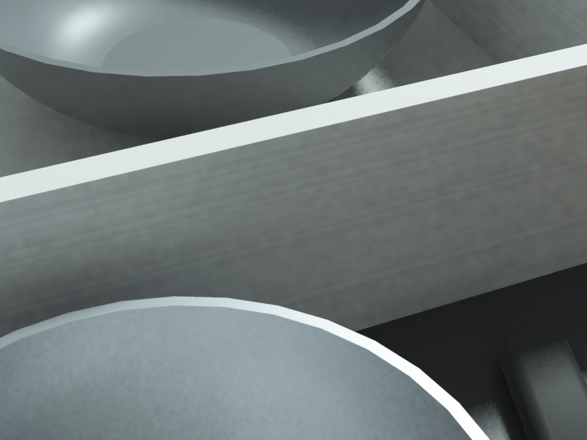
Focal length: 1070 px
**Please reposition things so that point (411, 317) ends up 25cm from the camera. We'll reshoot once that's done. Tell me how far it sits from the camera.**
~31.3cm

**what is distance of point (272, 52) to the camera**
~41.6cm

